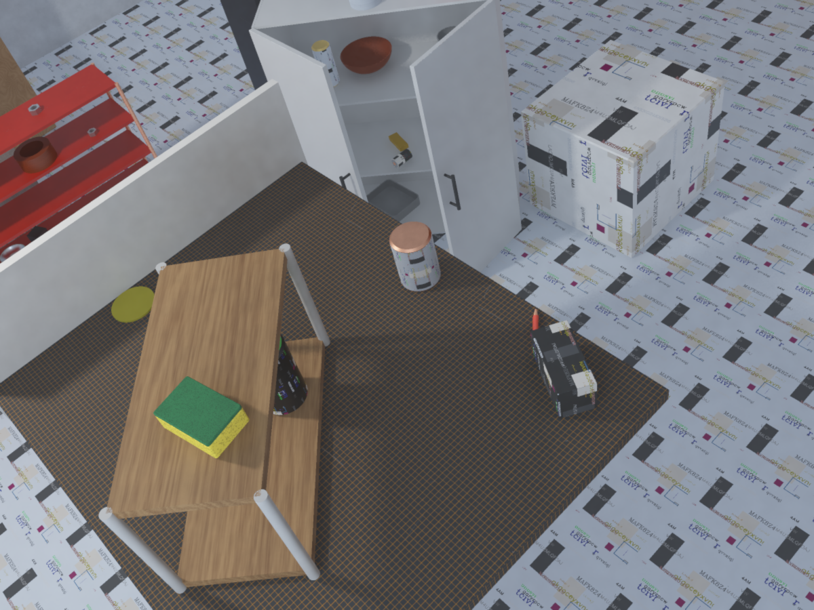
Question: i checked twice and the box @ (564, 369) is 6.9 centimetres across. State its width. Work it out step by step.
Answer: True size ≈ 6.9 cm (from the question)
So the width is 6.9 cm.
